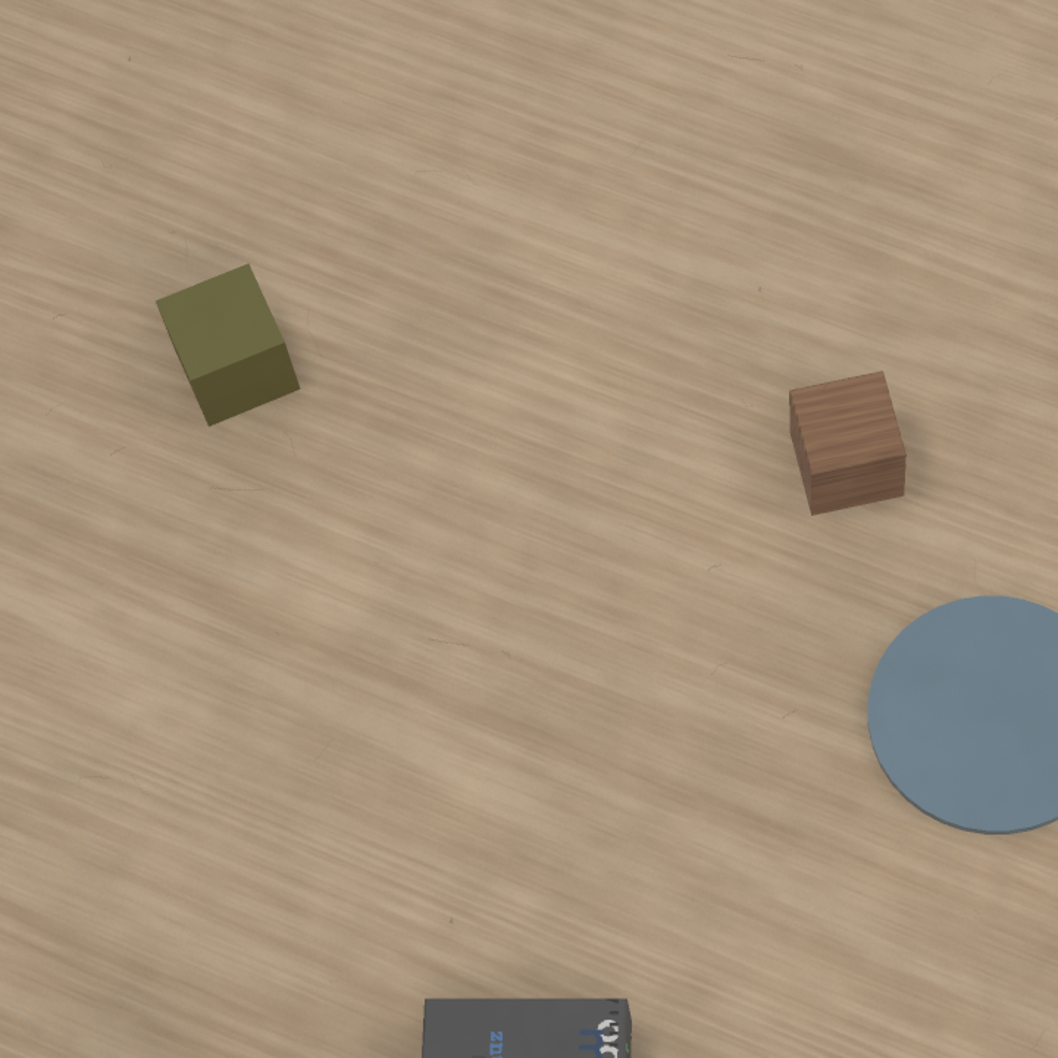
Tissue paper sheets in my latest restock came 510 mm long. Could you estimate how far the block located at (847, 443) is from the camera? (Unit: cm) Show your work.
Real span ≈ 3.7 cm
Endpoints: (796, 453), (898, 432)
Span in the image = √((898 − 796)² + (453 − 432)²) = 104 px
Focal length ≈ 3070 px
Depth = focal length × real span / span in the image = 3070 × 3.7 / 104 = 109.2 cm
